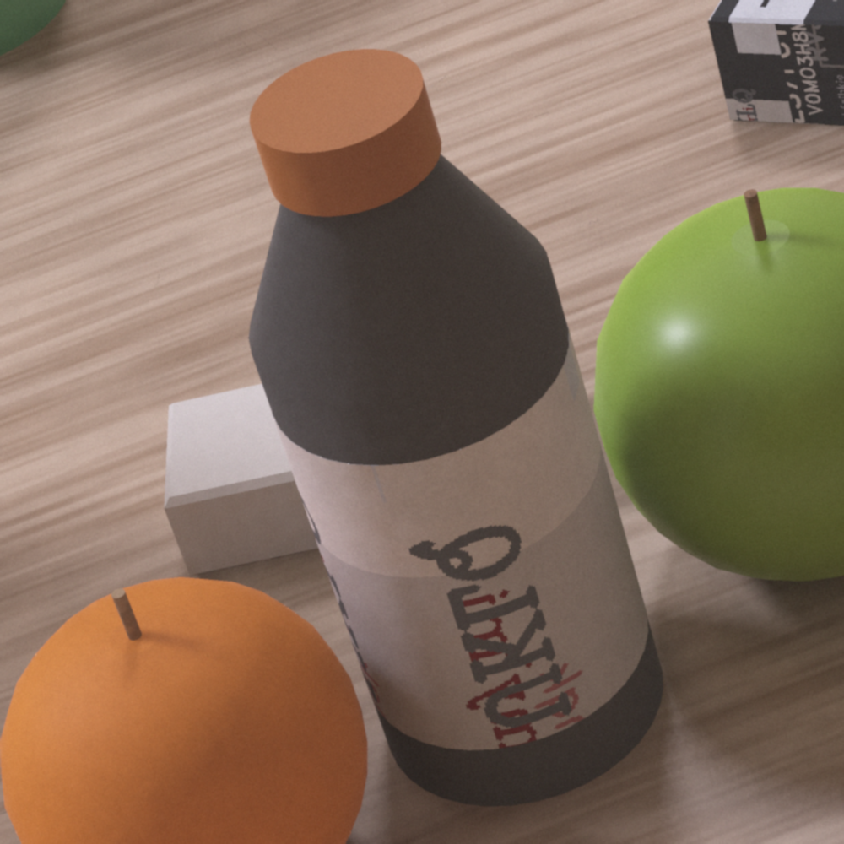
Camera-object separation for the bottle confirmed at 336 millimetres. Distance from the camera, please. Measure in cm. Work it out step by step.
Depth ≈ 33.6 cm (from the question)
Answer: 33.6 cm
